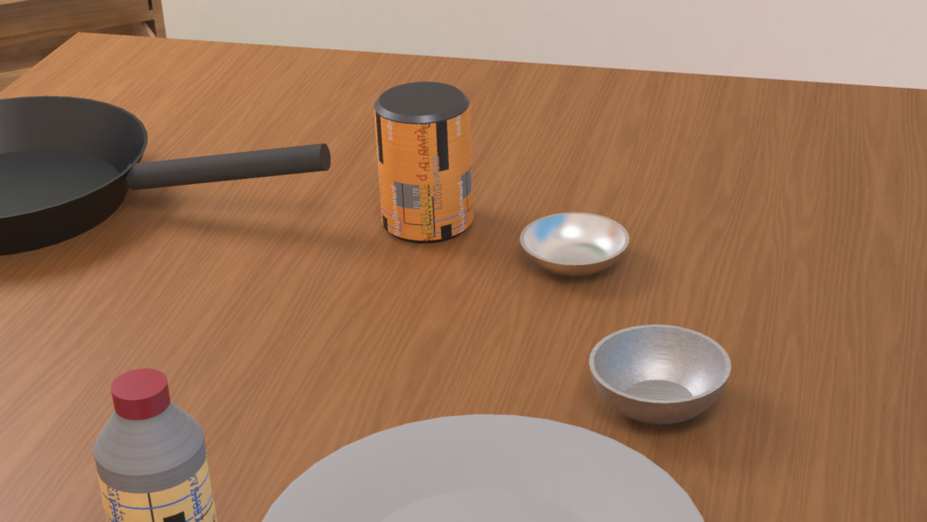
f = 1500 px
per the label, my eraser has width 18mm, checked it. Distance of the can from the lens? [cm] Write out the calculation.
True size ≈ 7.2 cm
Edges: (378, 165), (471, 159)
Apparent size = √((471 − 378)² + (165 − 159)²) = 93 px
Depth = focal length × true size / apparent size = 1500 × 7.2 / 93 = 116.1 cm
